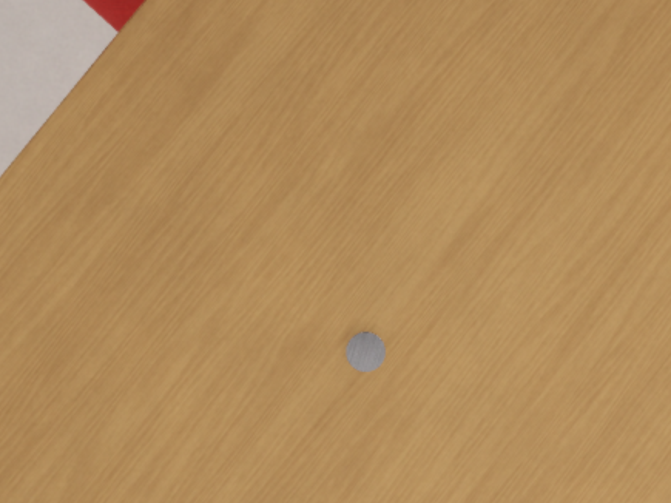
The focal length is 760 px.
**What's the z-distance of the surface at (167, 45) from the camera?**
About 44.1 centimeters.

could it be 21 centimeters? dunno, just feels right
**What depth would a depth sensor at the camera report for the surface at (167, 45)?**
About 44.1 centimeters.

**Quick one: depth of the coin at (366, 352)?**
About 43.2 centimeters.

